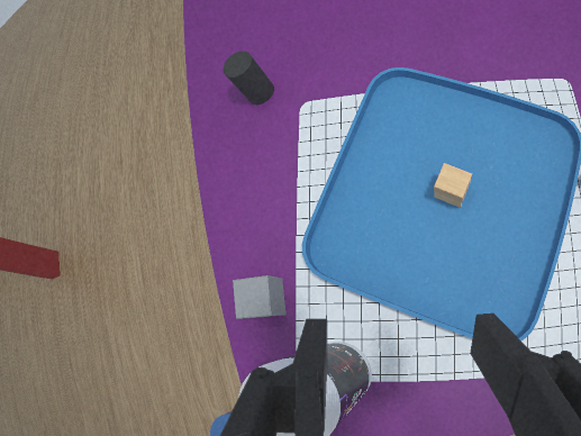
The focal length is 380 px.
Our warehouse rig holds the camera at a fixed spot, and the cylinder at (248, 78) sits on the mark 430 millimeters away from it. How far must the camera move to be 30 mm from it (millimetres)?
That would be 400 mm.

